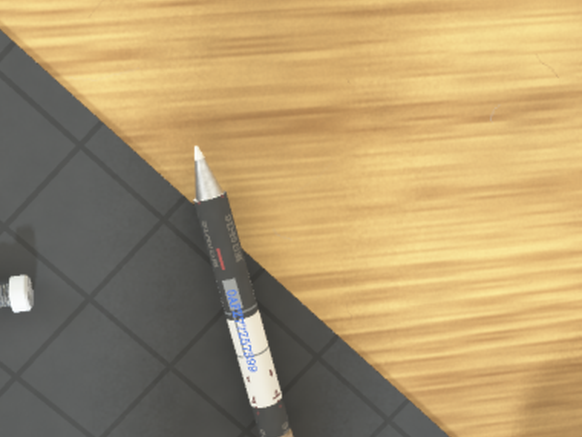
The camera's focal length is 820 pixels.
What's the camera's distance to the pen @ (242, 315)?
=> About 21.8 centimetres
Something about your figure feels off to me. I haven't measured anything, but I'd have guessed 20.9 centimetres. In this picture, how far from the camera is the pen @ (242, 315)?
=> About 21.8 centimetres
